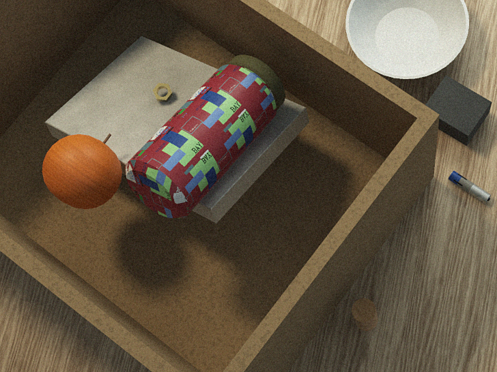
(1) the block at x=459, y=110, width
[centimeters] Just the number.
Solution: 5.7
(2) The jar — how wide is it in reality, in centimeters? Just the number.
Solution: 6.4
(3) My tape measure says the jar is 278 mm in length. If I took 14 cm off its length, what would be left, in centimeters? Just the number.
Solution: 13.8
